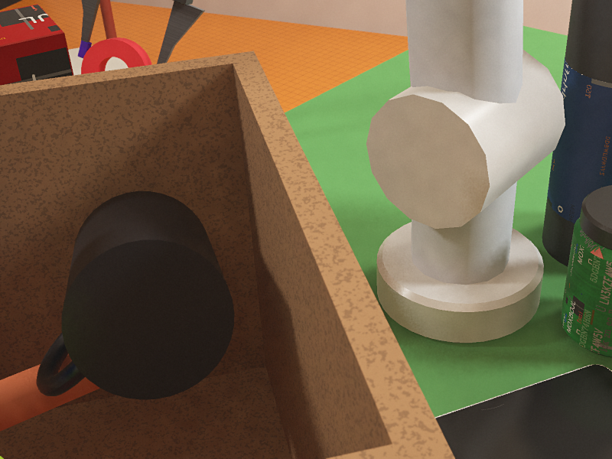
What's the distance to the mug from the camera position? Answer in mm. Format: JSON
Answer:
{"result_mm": 366}
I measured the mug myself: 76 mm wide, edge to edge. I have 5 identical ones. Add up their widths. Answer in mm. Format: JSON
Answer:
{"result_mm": 380}
